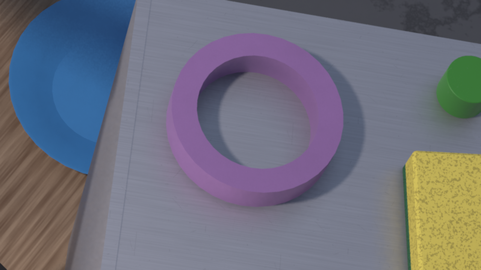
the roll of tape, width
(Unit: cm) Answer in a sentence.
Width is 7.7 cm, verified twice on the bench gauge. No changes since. It's 7.7 cm.
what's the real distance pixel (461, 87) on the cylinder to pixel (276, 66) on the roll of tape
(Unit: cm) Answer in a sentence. I get 8.5 cm.
